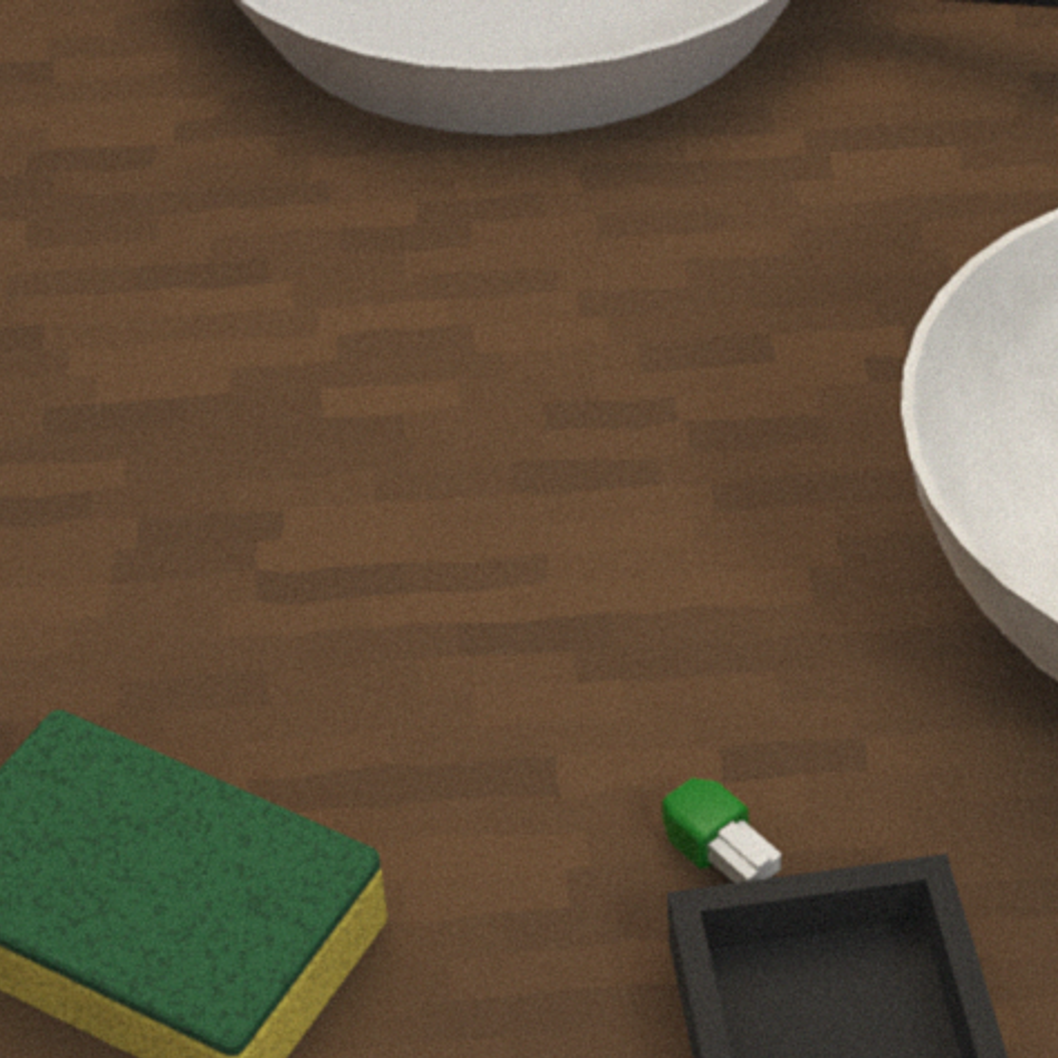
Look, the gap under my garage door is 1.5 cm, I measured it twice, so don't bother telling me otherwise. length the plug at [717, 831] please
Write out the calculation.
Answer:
Depth ≈ 71.1 cm
Edges: (673, 793), (766, 876)
Size in pixels = sqrt((766 - 673)^2 + (876 - 793)^2) = 125 px
Focal length ≈ 2760 px
Physical size = depth * size in pixels / focal length = 71.1 * 125 / 2760 = 3.2 cm
